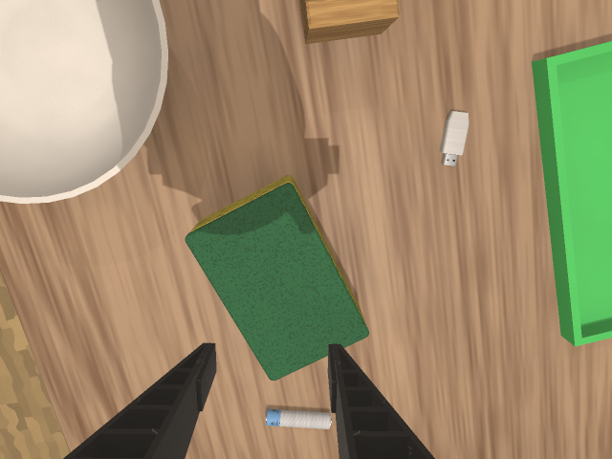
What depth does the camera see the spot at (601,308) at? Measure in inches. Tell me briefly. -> Around 11.1 inches.
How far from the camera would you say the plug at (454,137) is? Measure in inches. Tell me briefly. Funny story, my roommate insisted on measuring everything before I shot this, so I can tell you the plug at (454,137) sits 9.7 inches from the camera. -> It's 9.7 inches.
